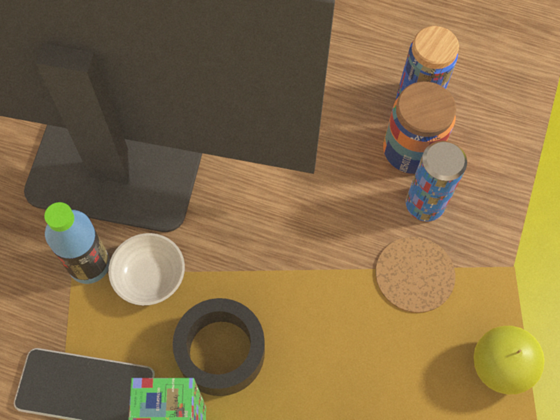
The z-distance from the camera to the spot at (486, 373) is 0.92 metres.
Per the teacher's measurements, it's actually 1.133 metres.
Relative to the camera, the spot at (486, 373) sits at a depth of 1.133 metres.
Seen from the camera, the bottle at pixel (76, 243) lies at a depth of 1.11 metres.
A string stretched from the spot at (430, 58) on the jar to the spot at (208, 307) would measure 0.507 metres.
